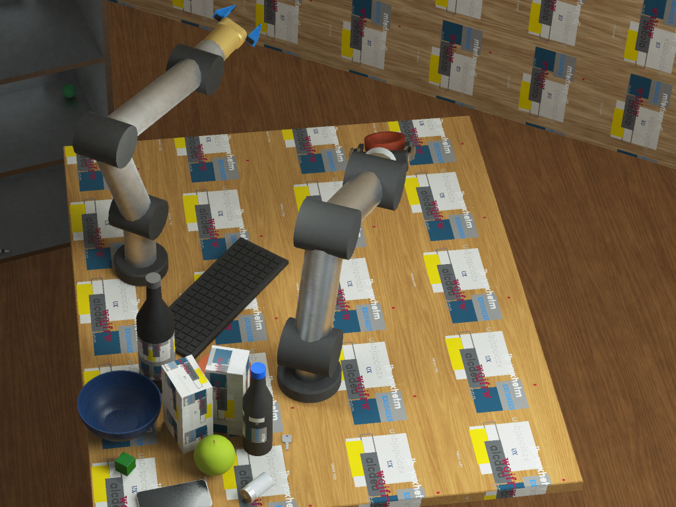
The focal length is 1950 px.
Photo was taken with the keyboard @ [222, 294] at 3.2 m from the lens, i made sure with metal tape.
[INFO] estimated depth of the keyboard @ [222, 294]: 3.2 m.
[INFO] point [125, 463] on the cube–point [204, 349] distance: 0.3 m.
